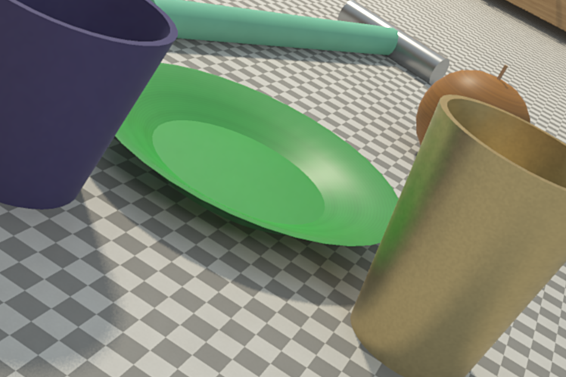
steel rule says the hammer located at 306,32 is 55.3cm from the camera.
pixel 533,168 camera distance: 29.8cm
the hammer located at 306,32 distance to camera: 55.3cm
